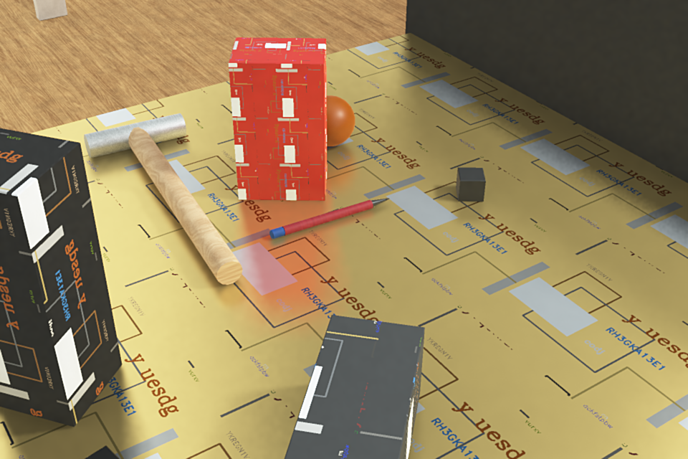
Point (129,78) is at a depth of 3174 millimetres.
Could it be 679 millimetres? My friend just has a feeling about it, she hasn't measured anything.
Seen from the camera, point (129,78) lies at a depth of 3174 millimetres.
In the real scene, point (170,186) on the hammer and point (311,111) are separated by 163 millimetres, point to point.
